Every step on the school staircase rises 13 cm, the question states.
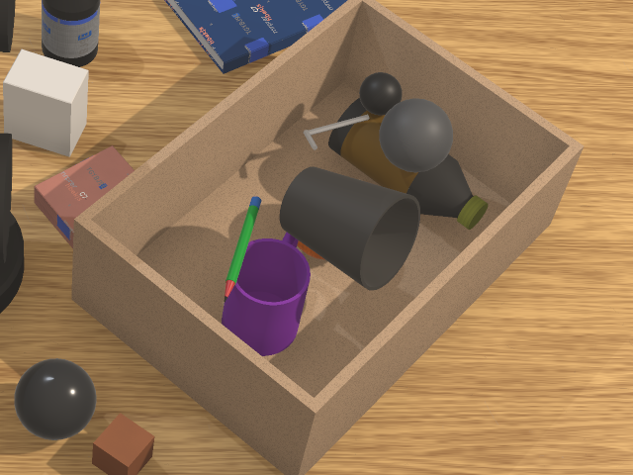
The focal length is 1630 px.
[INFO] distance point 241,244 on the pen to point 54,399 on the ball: 21 cm
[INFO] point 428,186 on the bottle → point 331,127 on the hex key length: 11 cm
